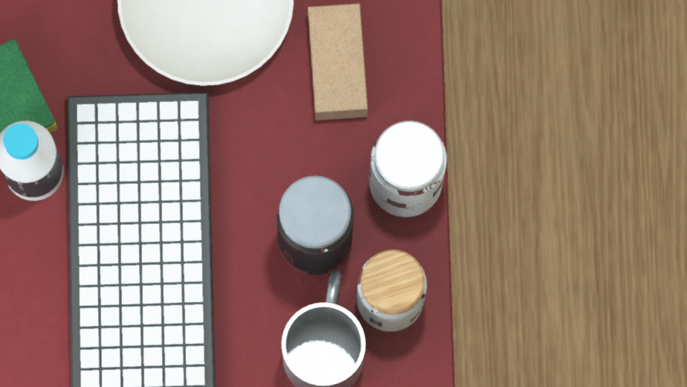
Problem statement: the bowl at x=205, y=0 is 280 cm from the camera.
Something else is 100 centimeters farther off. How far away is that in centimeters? 380 centimeters
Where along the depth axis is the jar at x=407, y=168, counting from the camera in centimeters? 265 centimeters
